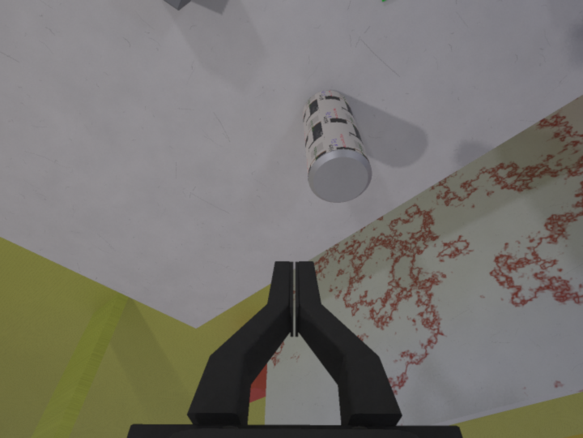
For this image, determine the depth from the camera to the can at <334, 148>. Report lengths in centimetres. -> 26.1 centimeters.
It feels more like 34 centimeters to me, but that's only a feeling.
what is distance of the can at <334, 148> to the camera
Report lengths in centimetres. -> 26.1 centimeters.
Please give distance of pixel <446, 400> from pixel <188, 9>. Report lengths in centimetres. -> 58.7 centimeters.
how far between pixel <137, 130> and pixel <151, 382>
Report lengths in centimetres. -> 239.7 centimeters.
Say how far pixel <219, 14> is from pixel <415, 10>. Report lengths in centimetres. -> 18.3 centimeters.
